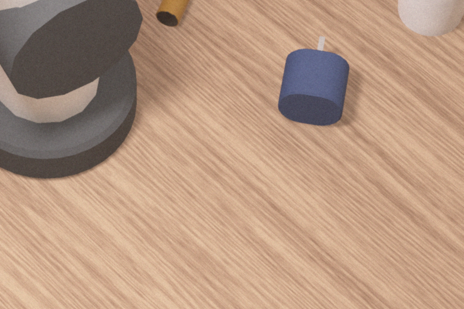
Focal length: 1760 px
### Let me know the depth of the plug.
1.21 m

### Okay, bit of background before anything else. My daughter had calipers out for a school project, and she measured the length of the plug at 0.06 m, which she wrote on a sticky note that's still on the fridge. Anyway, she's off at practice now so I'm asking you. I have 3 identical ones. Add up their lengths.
0.18 m

